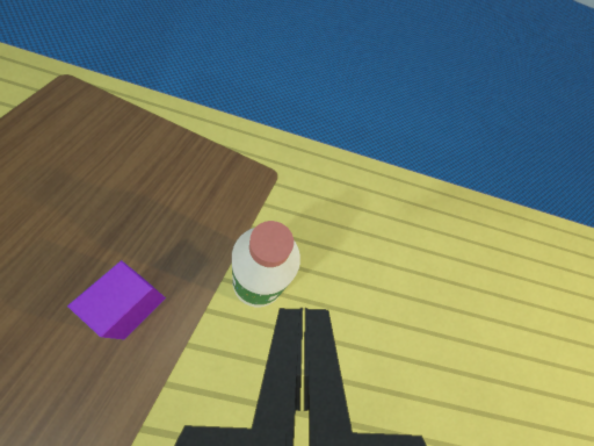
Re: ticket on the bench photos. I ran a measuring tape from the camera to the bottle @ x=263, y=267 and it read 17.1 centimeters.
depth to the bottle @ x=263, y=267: 17.1 centimeters
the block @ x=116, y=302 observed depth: 18.7 centimeters
